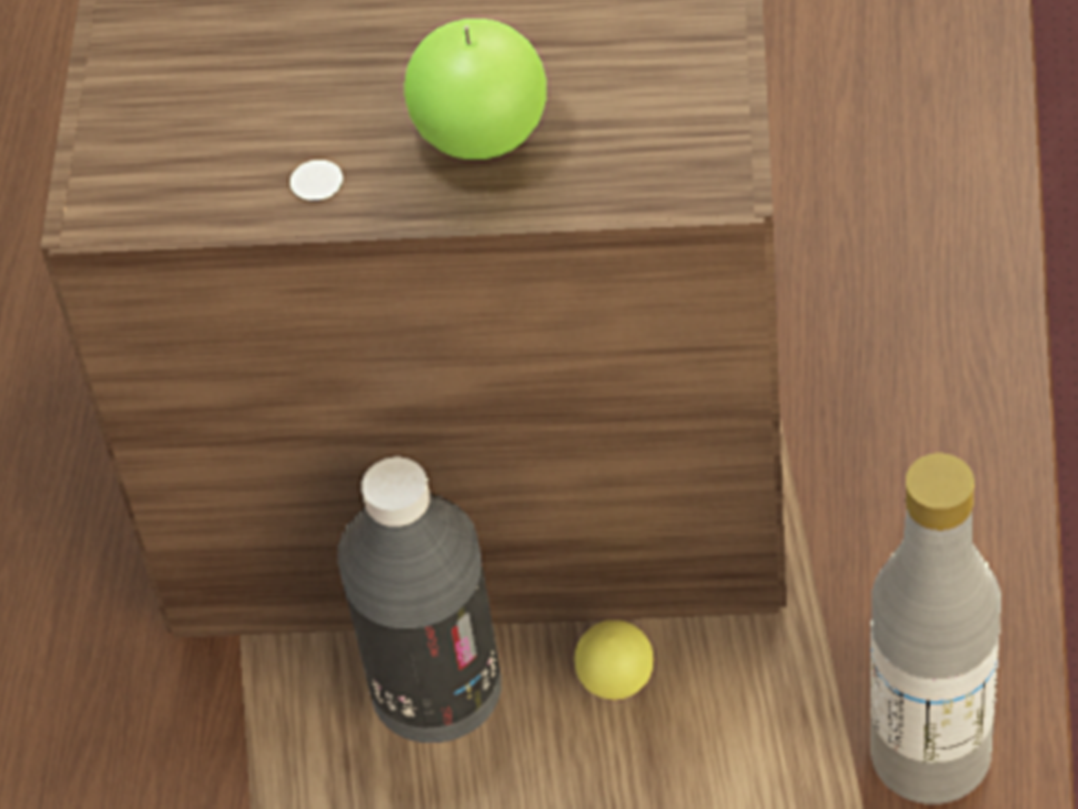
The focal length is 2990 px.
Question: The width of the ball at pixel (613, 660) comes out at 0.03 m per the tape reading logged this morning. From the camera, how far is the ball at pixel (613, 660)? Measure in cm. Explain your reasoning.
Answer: True span ≈ 3.0 cm, as given
Endpoints: (576, 659), (651, 659)
Span in the image = 651 − 576 = 75 px
Distance from the camera = focal length × true span / span in the image = 2990 × 3.0 / 75 = 119.6 cm
